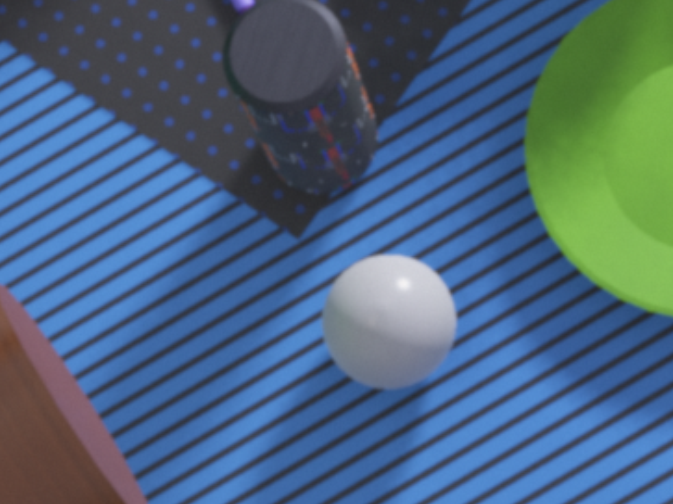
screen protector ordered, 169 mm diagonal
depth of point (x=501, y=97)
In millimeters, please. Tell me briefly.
It's roughly 1117 mm from the lens.
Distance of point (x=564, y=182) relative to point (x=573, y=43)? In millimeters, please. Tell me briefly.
Roughly 65 mm.
